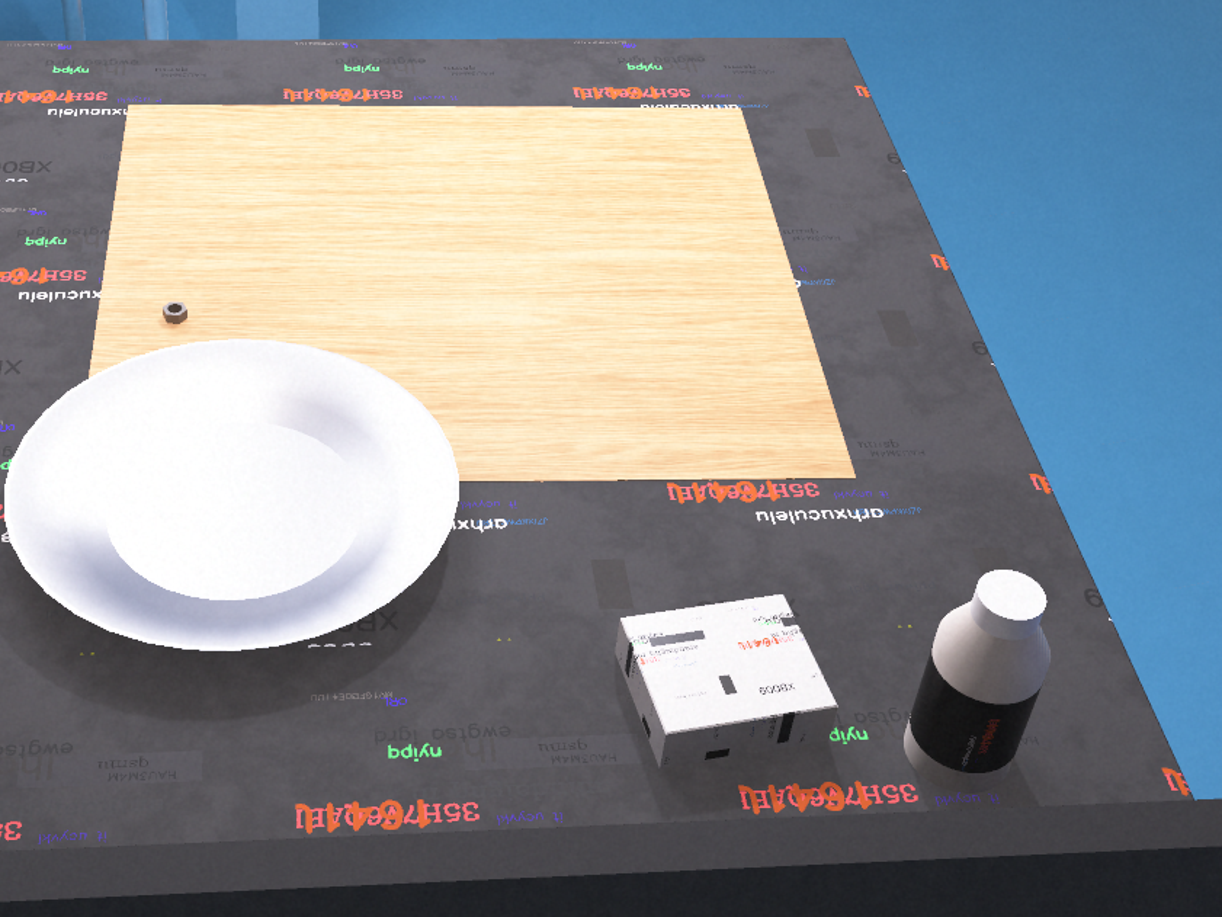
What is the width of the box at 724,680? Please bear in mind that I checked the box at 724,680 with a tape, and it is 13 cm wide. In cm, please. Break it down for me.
True span = 13.0 cm, as given
No estimate is needed, so the answer is 13.0 cm.
